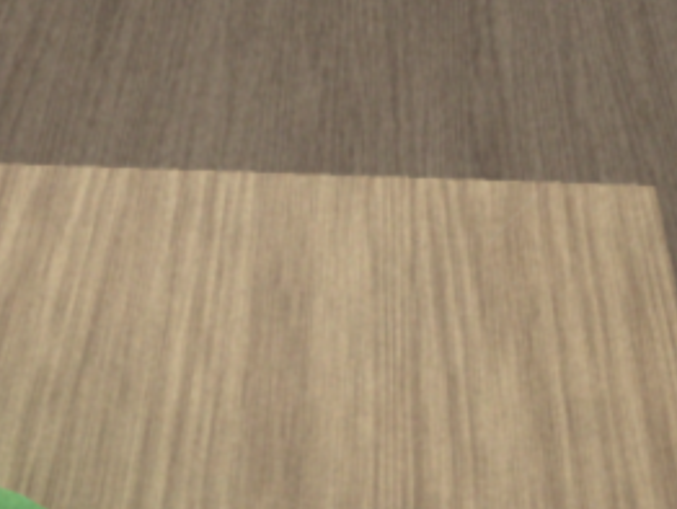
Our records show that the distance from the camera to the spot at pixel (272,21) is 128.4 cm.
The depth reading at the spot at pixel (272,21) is 128.4 cm.
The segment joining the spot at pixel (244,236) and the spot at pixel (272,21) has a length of 114.7 cm.
